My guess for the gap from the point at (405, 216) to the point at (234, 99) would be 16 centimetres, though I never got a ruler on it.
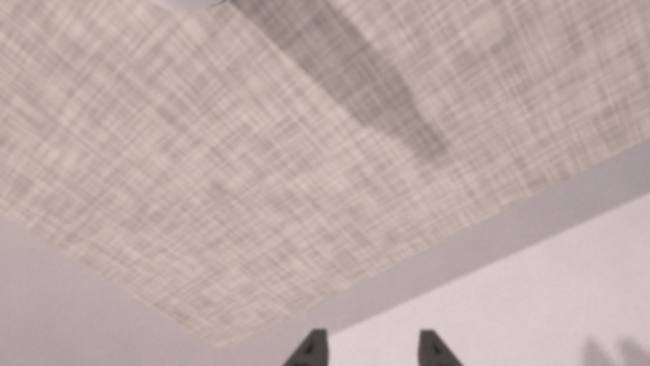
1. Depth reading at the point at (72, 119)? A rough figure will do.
39 centimetres
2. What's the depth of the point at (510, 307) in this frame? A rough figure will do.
46 centimetres
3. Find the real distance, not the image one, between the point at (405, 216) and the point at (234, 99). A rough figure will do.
21 centimetres
